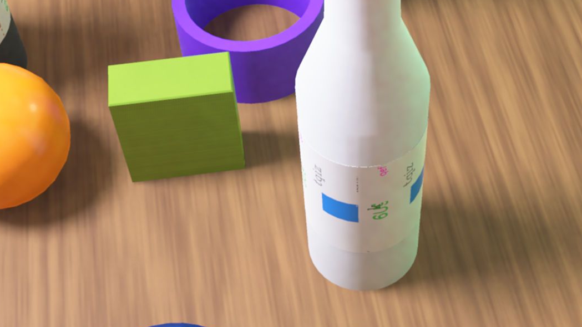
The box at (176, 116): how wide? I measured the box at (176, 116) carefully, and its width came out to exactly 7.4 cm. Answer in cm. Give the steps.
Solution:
Actual size = 7.4 cm (your figure)
So the width is 7.4 cm.
